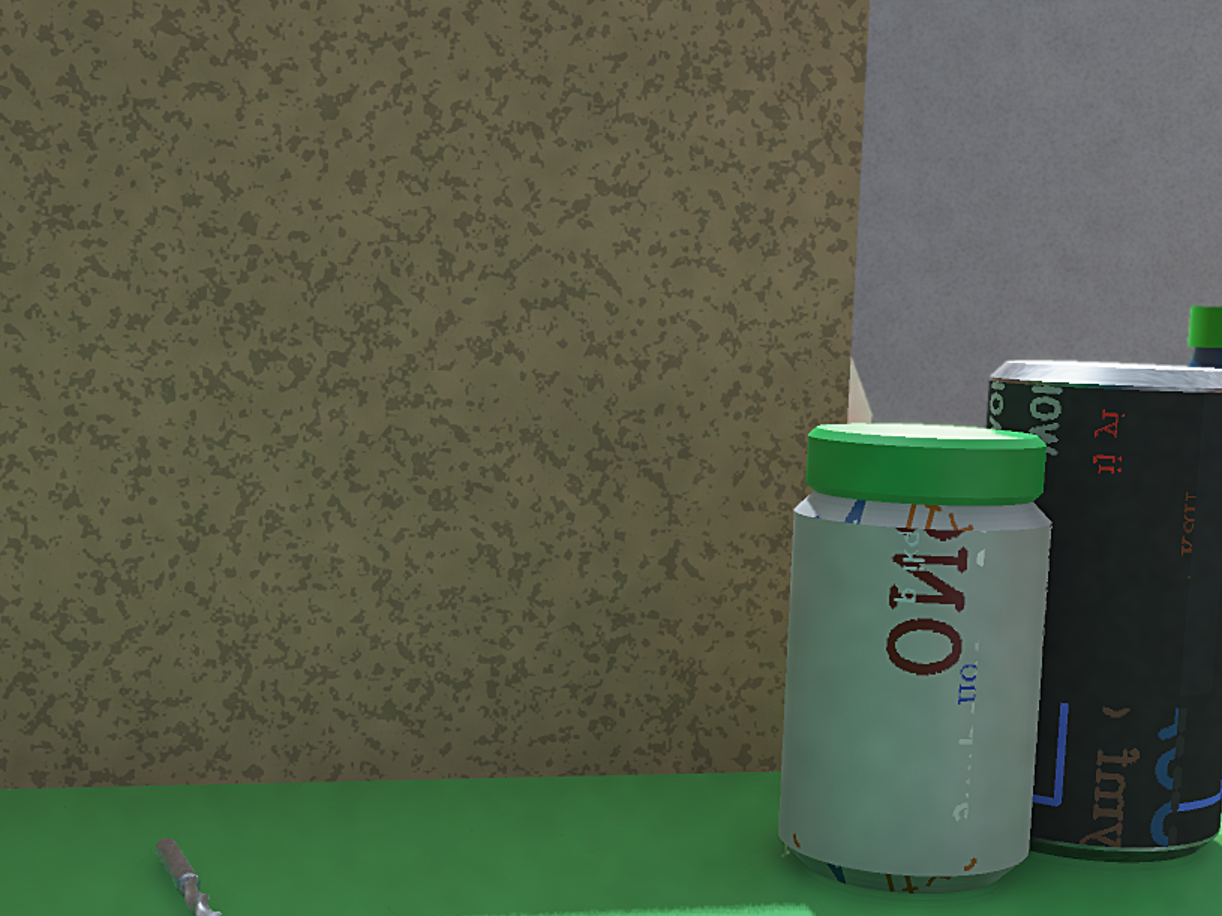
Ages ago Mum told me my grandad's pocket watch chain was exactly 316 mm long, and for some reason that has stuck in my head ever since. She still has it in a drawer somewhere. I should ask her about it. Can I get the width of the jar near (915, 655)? Just about 58 mm.
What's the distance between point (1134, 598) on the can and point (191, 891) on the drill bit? Roughly 231 mm.
